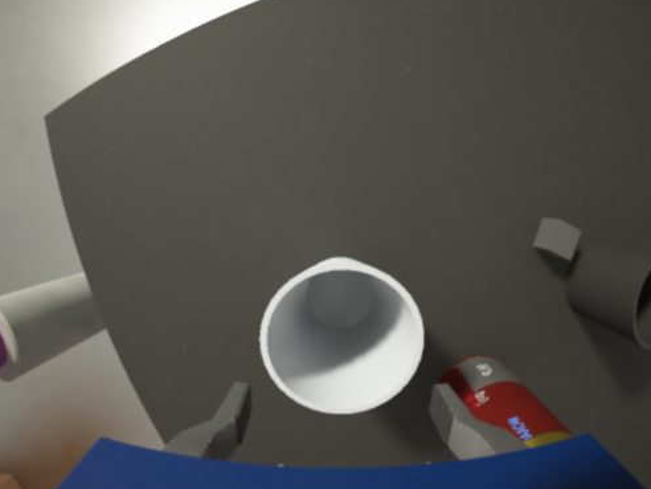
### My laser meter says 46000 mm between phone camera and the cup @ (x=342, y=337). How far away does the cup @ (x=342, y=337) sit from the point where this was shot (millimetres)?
That 46000 mm doesn't fit this picture. I'd estimate 252 mm.

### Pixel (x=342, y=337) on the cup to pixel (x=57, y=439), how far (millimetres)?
Around 1740 mm.

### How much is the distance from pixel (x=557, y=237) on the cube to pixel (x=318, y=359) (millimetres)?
Around 190 mm.

